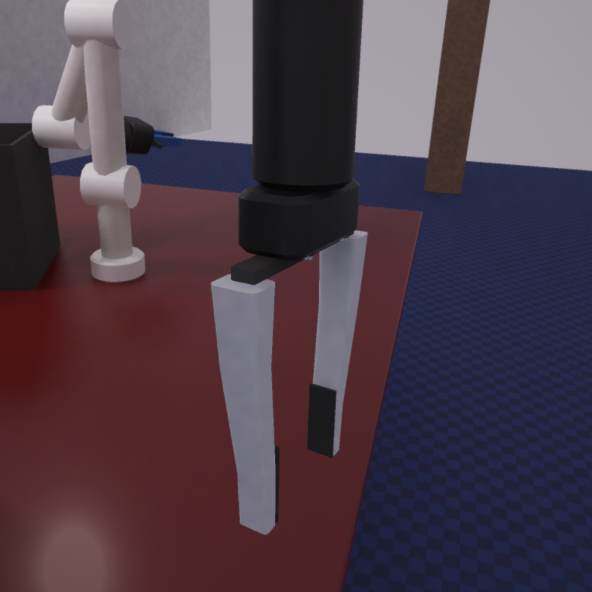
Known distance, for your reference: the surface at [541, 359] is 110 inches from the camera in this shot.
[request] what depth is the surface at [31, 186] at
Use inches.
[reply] 48.7 inches
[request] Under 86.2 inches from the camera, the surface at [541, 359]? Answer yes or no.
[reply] no
